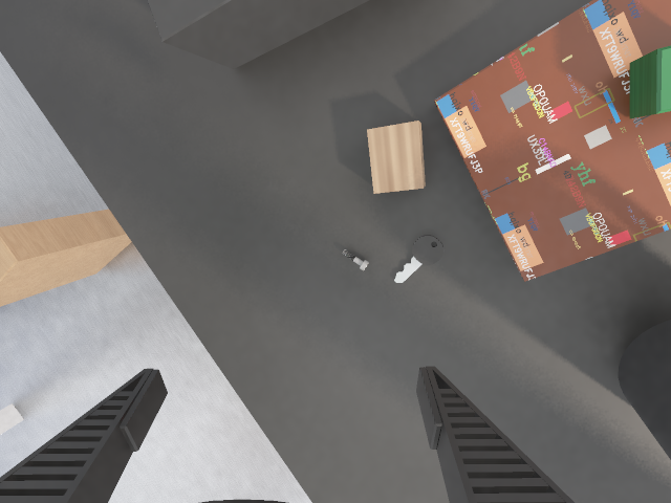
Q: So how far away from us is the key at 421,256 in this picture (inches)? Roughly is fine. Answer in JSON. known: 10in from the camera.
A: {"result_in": 10}
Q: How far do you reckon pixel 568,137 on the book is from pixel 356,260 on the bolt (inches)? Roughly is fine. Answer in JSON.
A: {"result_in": 6}
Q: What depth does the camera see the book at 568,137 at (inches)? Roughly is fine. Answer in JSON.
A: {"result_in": 8}
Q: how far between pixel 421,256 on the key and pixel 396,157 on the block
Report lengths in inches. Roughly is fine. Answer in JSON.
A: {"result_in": 3}
